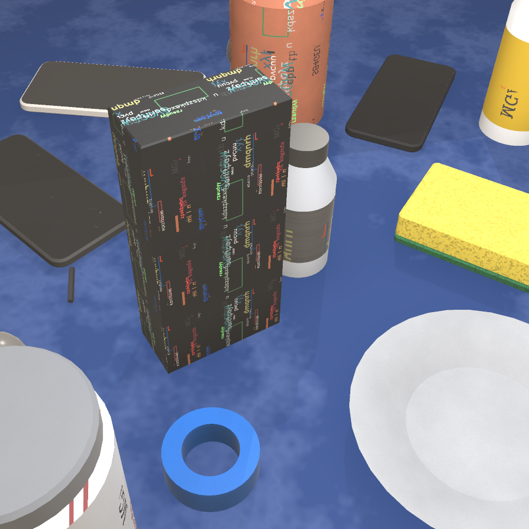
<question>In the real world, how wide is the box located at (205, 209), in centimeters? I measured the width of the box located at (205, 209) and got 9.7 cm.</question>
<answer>9.7 cm wide.</answer>
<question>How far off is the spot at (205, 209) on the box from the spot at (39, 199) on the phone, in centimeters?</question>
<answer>I get 24.6 cm.</answer>
